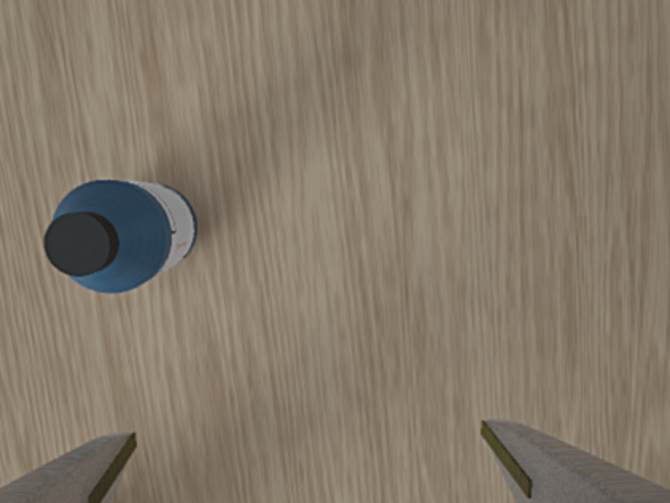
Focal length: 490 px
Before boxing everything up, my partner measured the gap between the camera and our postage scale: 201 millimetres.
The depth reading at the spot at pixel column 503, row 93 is 365 millimetres.
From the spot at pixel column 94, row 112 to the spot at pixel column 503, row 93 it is 291 millimetres.
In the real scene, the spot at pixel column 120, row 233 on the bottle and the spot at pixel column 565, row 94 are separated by 319 millimetres, point to point.
